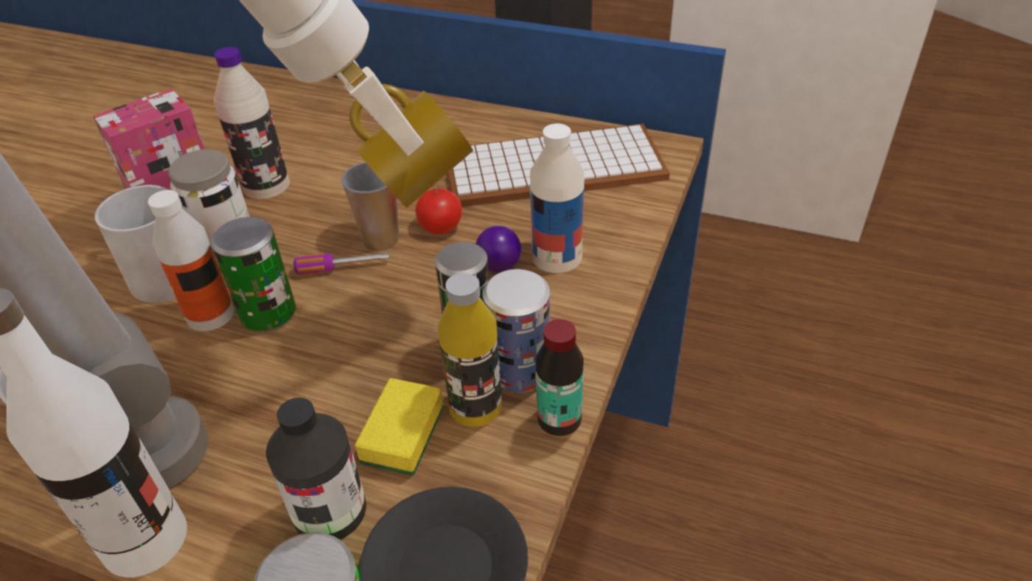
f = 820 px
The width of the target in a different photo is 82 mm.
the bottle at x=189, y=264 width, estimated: 55 mm
